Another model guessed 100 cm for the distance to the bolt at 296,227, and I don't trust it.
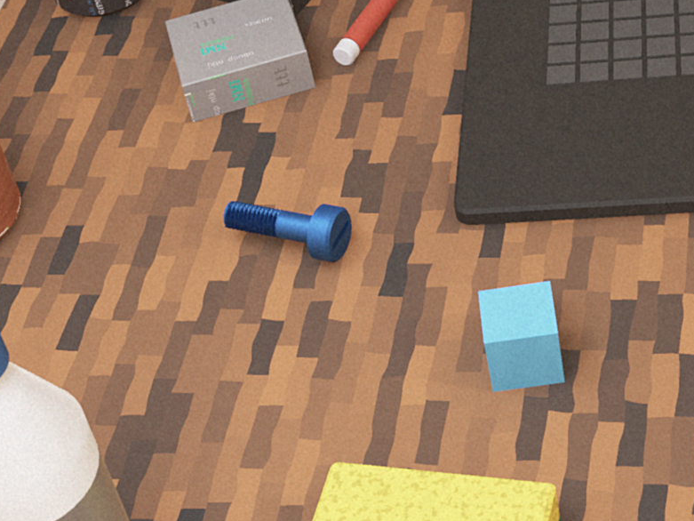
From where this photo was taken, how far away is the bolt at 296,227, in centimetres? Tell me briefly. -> About 97.5 cm from the camera.
